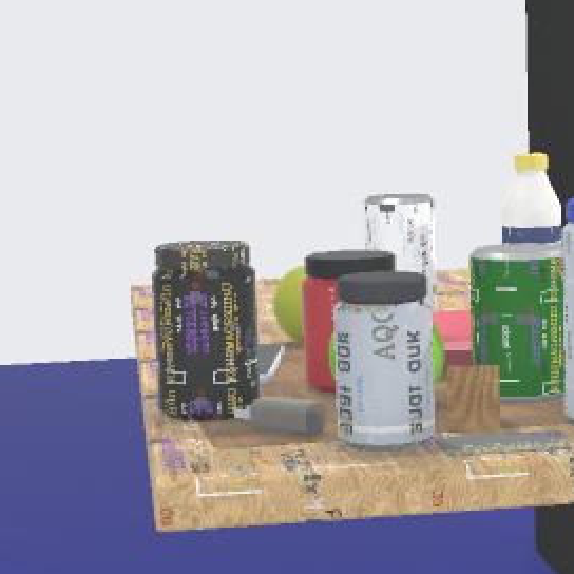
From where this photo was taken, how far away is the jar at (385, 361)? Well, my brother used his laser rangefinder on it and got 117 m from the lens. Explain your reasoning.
117 m can't be right, so I'll go by the picture.
Physical size: about 11.5 cm
Endpoints: (381, 273), (386, 450)
Apparent size = sqrt((386 - 381)^2 + (450 - 273)^2) = 177 px
Focal length: about 1830 px
Distance from the camera = focal length * physical size / apparent size = 1830 * 11.5 / 177 = 118.9 cm
